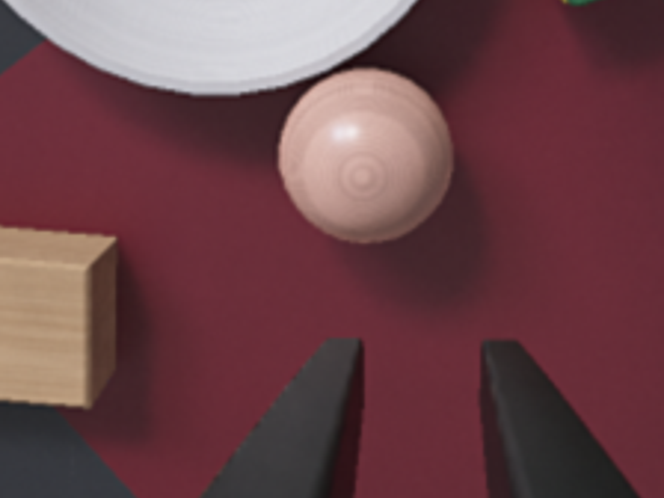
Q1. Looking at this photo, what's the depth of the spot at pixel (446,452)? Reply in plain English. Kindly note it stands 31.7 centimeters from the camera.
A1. Using the given value, 31.7 centimeters.

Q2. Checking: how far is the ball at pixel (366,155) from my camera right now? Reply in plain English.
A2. The camera is 24 centimeters from the ball at pixel (366,155).

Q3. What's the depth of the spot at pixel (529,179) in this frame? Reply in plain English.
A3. Depth: 28.6 centimeters.

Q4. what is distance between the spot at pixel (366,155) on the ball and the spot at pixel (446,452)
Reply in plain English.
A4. 12.1 centimeters

